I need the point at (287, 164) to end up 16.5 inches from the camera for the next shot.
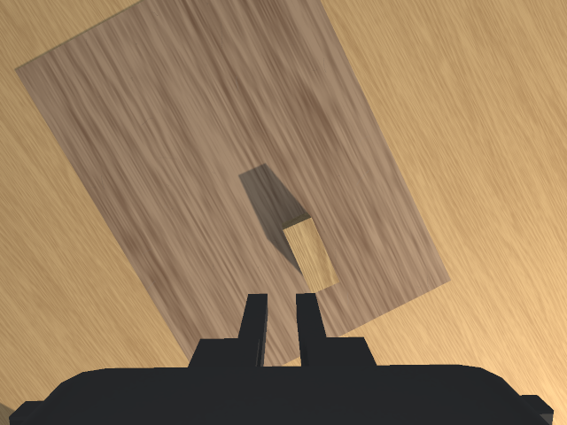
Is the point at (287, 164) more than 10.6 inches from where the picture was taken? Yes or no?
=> Yes
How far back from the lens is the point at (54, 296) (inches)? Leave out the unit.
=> 15.3
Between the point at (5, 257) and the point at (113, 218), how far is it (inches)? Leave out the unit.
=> 5.1
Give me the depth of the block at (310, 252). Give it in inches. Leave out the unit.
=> 13.6
